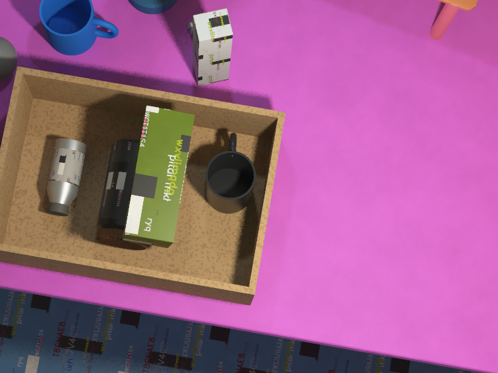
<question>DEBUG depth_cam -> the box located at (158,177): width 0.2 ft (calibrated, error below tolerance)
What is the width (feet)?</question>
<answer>0.2</answer>
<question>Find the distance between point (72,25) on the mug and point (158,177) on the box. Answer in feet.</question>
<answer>1.1</answer>
